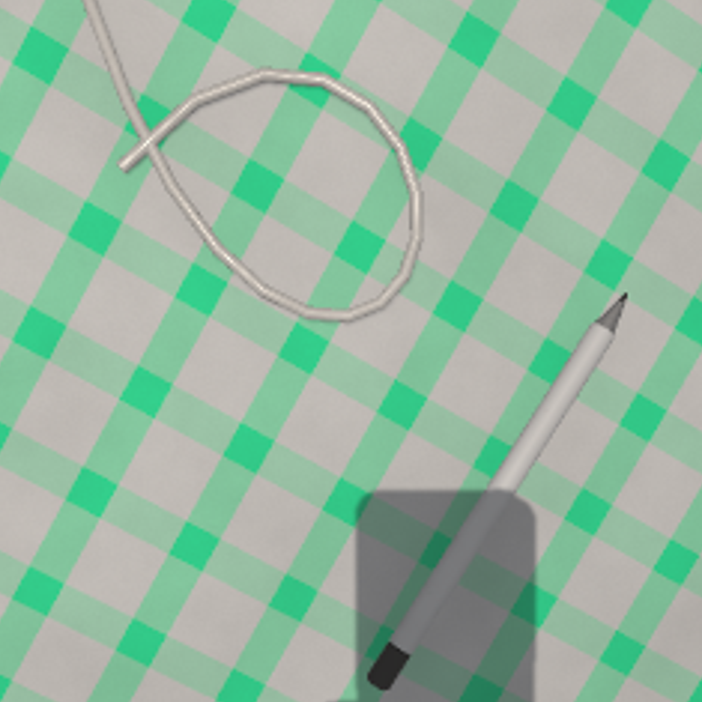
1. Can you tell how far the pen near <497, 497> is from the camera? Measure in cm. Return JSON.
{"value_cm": 28.5}
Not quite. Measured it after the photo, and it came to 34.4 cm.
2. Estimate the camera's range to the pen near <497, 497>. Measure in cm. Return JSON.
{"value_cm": 34.4}
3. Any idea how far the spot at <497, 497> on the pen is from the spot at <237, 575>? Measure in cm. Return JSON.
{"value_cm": 9.8}
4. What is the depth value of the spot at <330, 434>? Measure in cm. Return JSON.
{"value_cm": 35.1}
